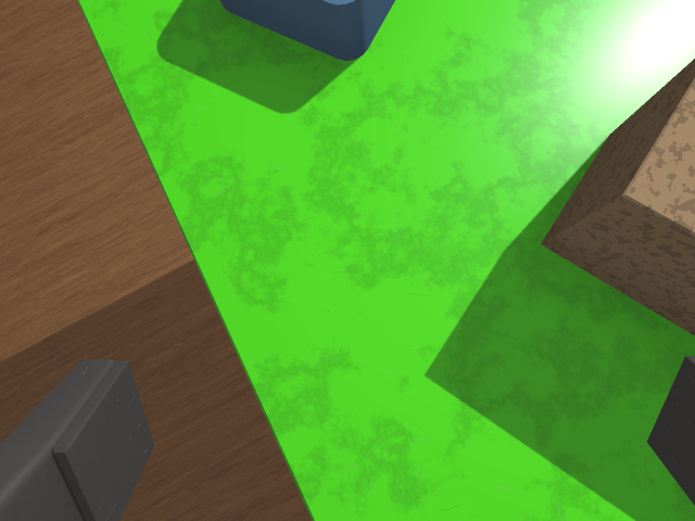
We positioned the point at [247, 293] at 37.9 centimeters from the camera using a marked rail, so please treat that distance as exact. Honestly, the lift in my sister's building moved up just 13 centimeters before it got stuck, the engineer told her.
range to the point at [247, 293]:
37.9 centimeters
